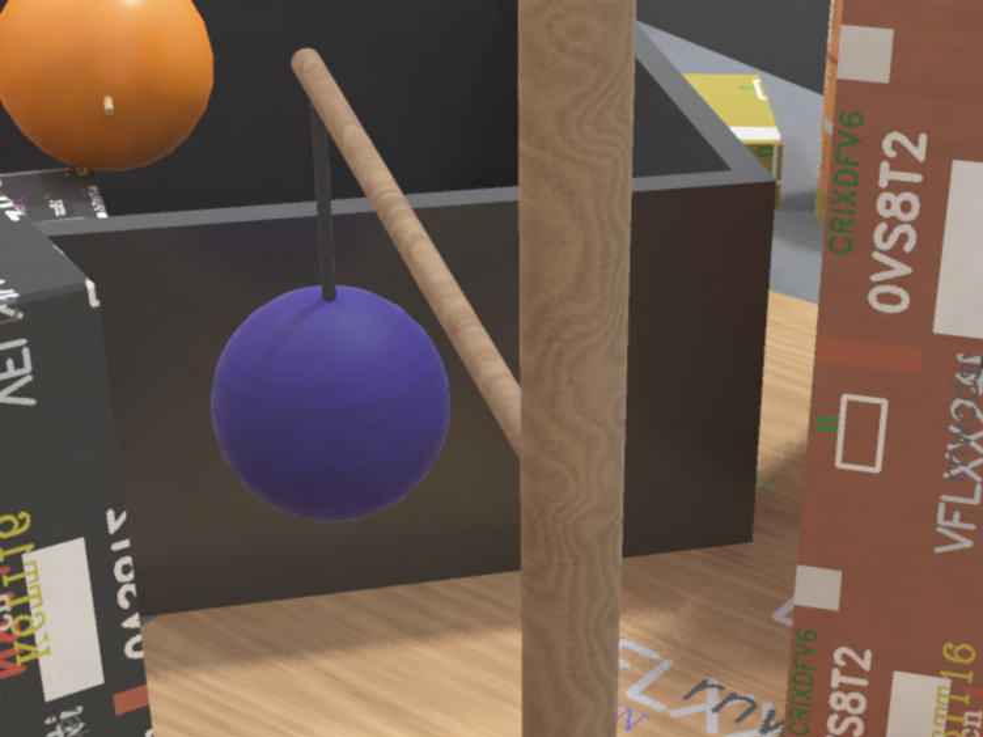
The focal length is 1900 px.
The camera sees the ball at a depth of 428 millimetres.
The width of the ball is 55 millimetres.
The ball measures 55 millimetres across.
